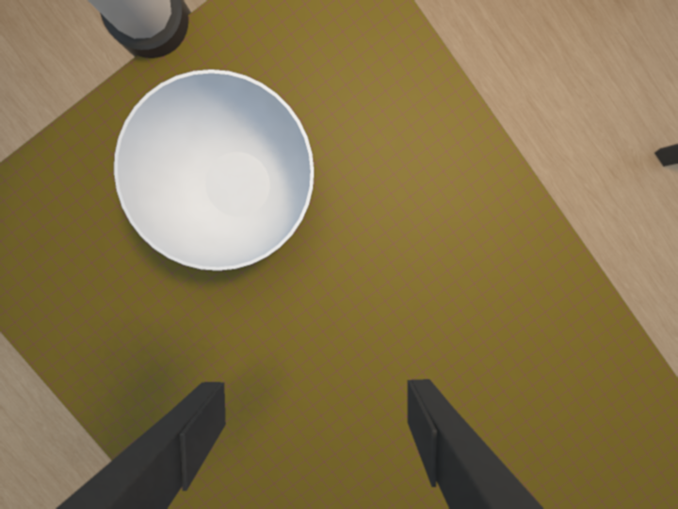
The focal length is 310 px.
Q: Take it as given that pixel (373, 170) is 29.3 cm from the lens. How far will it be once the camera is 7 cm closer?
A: 22.3 cm
